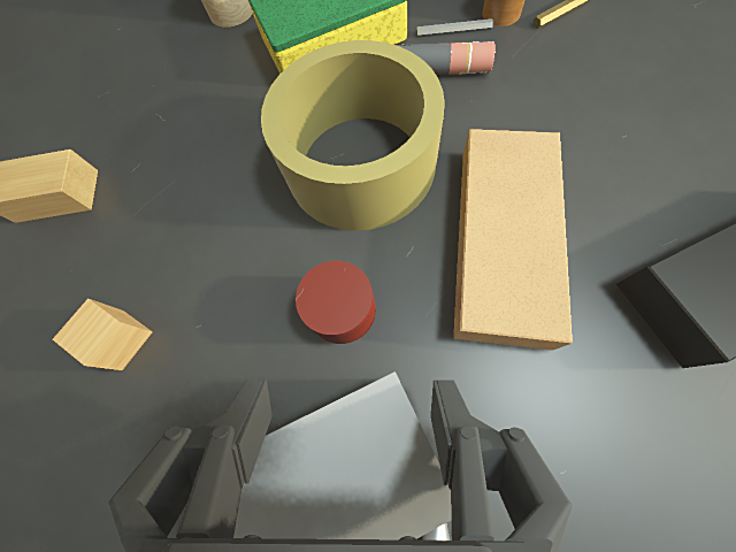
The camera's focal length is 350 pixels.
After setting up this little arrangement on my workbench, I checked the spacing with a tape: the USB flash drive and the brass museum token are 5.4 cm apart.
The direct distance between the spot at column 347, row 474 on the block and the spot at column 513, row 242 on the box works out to 13 cm.
